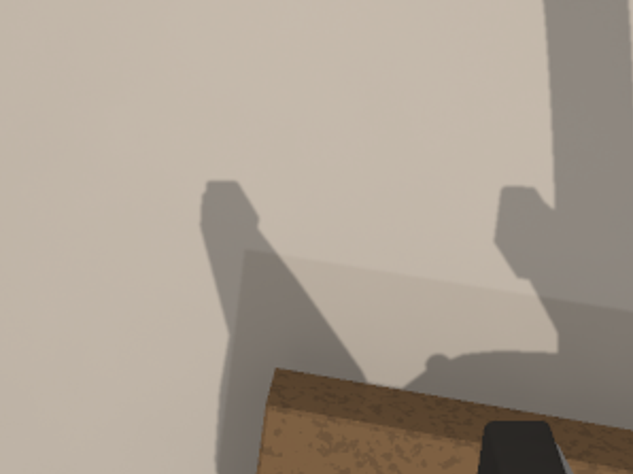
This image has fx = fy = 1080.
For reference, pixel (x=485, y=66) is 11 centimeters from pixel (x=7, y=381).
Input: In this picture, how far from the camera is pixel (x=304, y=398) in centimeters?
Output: 19.7
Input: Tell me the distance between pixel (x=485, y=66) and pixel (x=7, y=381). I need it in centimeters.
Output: 11
